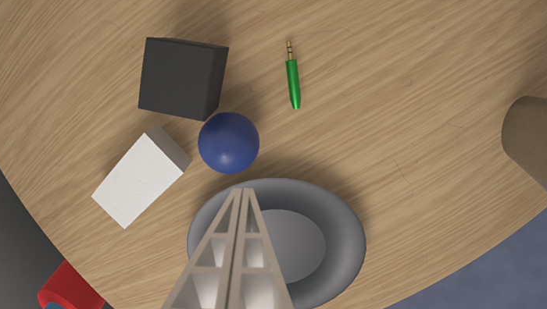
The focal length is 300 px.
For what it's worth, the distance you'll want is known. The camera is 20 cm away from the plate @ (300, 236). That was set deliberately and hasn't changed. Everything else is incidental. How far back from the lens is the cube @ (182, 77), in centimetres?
~13.1 cm
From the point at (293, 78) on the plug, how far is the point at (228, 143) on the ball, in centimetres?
~5.1 cm
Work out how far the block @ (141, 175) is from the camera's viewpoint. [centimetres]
~16.7 cm
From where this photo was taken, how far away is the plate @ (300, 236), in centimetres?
20 cm
